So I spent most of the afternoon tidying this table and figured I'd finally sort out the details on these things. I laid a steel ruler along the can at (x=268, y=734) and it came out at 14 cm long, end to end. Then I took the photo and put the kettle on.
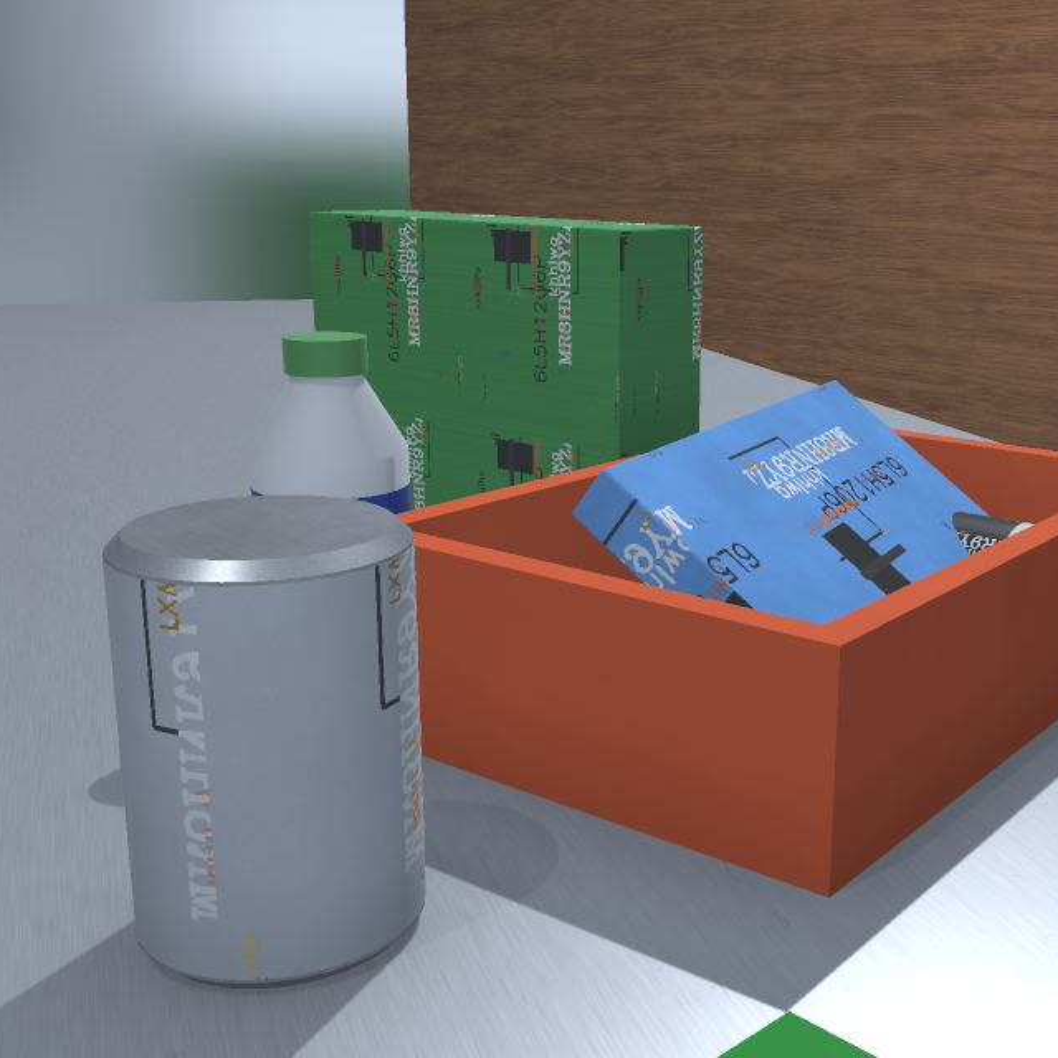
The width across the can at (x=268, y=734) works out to 8 cm.
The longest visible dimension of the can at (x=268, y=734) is 14 cm.
